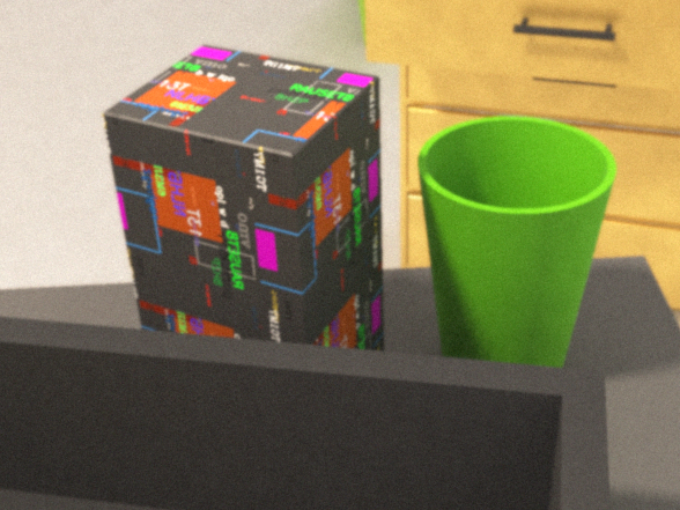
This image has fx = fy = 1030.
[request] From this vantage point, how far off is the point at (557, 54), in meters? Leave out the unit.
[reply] 1.317
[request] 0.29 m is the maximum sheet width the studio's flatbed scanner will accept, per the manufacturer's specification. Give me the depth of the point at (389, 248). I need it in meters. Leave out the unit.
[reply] 1.951
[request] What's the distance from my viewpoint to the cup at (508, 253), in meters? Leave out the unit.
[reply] 0.364
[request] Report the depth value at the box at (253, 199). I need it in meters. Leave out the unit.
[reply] 0.327
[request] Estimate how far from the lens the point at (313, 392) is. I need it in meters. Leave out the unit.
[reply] 0.32
